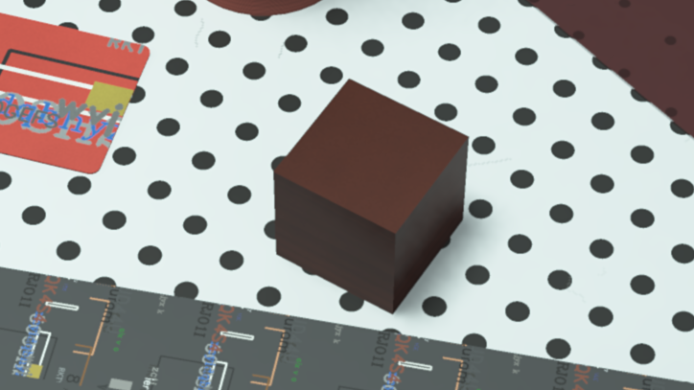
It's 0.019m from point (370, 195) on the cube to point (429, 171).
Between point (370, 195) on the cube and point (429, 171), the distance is 0.019m.
